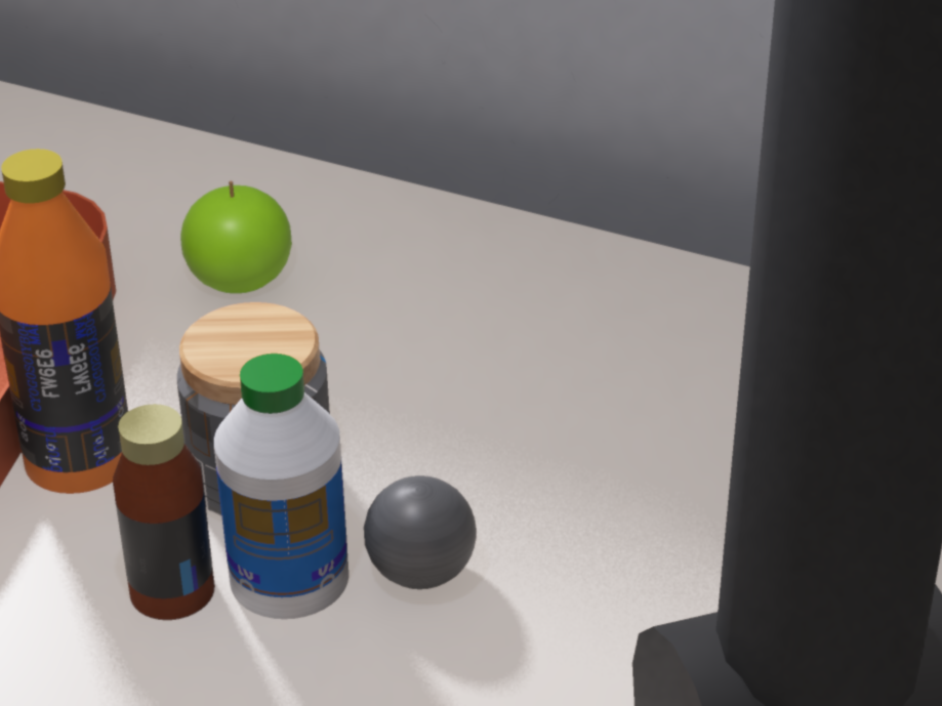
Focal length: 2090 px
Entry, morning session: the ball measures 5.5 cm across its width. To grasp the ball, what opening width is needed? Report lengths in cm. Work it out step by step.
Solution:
Actual span ≈ 5.5 cm (from the question)
There's nothing to calculate: the width is 5.5 cm.
